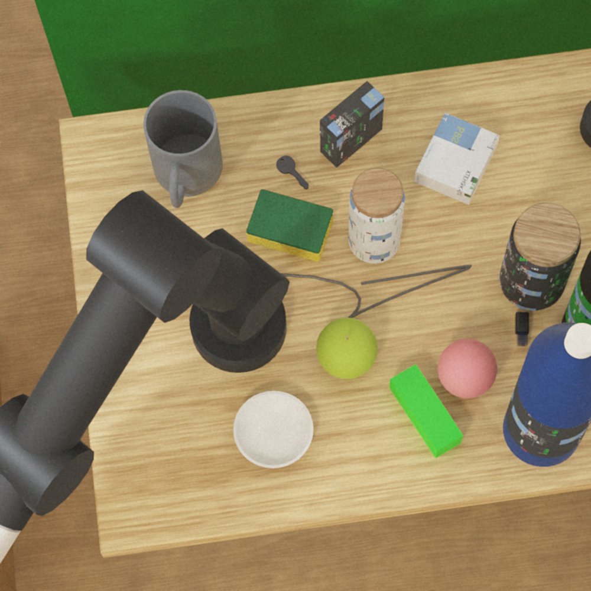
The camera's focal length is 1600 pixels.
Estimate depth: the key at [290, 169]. About 1.92 metres from the camera.
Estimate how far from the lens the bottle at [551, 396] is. The camera is 1.57 metres from the bottle at [551, 396].
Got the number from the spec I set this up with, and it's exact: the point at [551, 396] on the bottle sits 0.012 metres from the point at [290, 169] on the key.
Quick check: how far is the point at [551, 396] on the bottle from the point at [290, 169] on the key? 0.012 metres can't be right. It looks like about 0.5 metres.
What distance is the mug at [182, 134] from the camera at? Its depth is about 1.93 metres.
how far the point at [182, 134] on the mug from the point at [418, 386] That's roughly 0.43 metres.
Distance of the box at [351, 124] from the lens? Roughly 1.85 metres.
